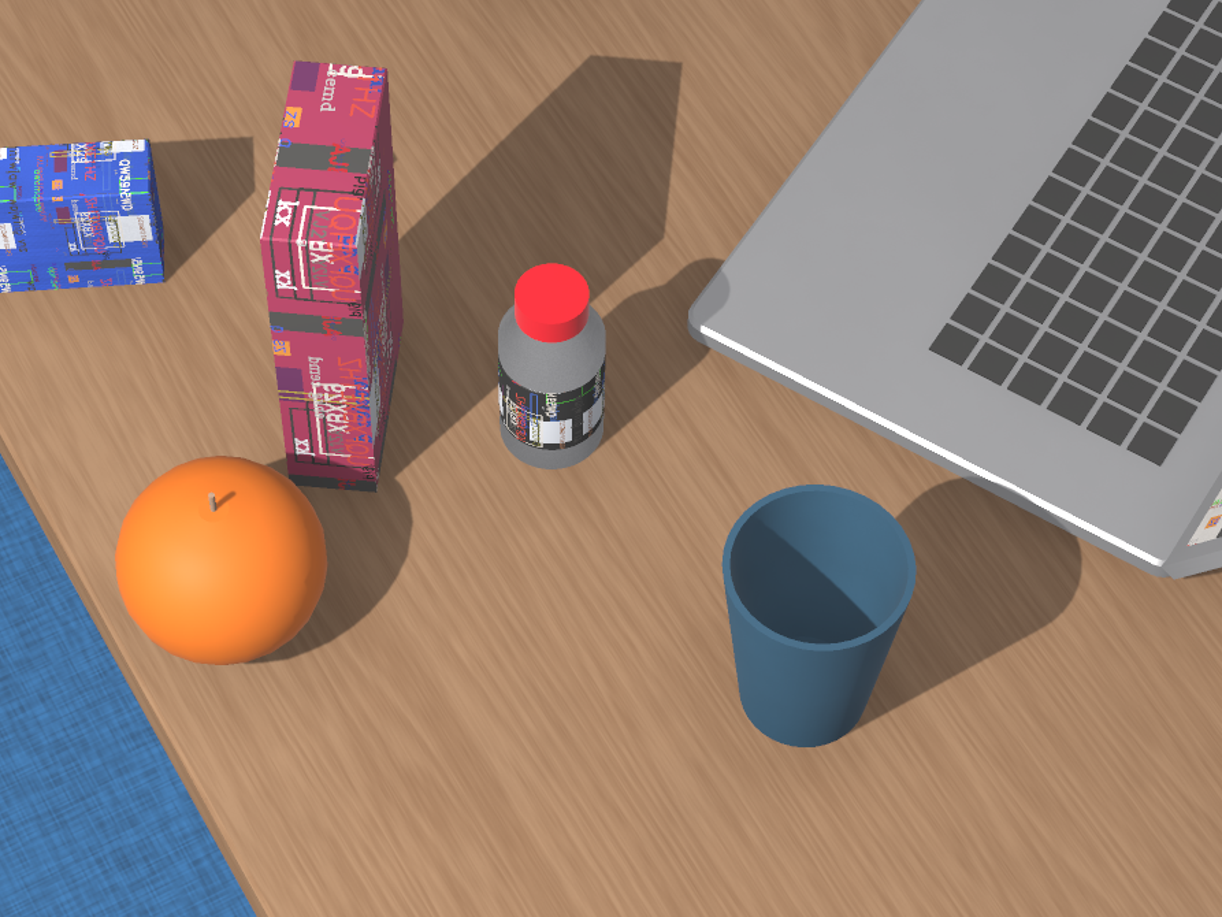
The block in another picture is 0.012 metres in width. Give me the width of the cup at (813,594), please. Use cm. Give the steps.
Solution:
Depth ≈ 127.0 cm
Opposite edges: (730, 626), (909, 602)
Apparent size = √((909 − 730)² + (626 − 602)²) = 181 px
Focal length ≈ 3330 px
True size = depth × apparent size ÷ focal length = 127.0 × 181 ÷ 3330 = 6.9 cm
